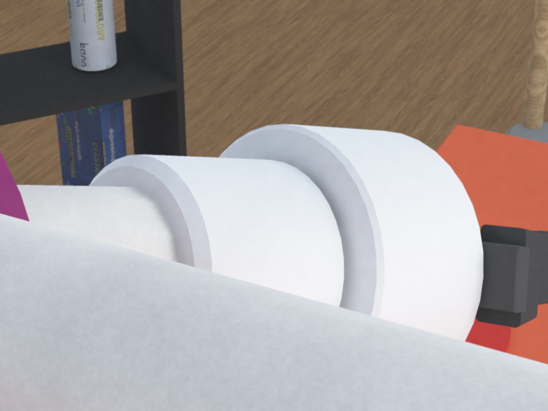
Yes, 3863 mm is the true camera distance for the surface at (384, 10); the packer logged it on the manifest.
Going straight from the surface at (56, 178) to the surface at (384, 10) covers 1352 mm.
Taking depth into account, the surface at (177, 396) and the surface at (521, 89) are 3253 mm apart.
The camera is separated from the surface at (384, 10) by 3863 mm.
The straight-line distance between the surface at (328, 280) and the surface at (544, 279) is 111 mm.
